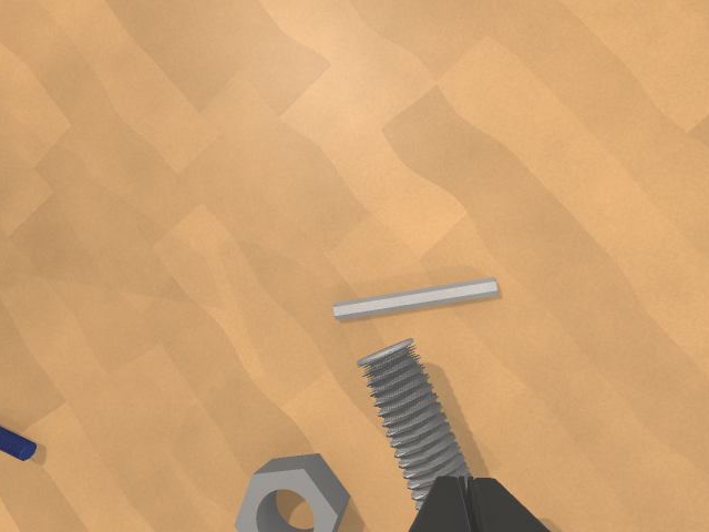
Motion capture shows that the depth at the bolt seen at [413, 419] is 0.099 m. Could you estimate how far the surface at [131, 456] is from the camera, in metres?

0.138 m

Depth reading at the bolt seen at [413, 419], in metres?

0.099 m

